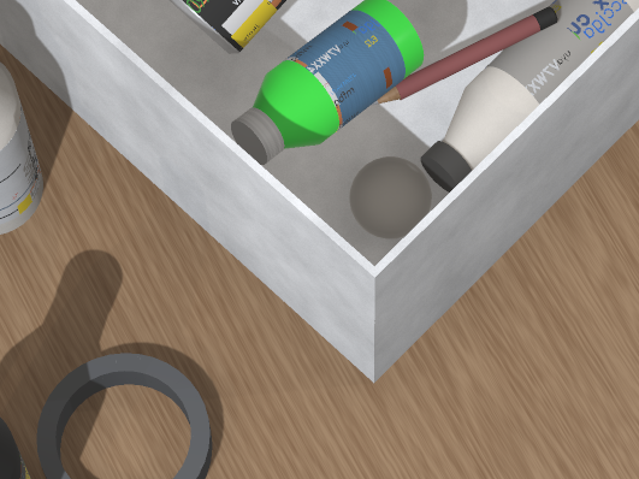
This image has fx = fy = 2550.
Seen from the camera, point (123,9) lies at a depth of 155 cm.
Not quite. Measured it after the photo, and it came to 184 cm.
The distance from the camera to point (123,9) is 184 cm.
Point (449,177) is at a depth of 174 cm.
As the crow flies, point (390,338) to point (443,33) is 26 cm.
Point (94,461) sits 172 cm from the camera.
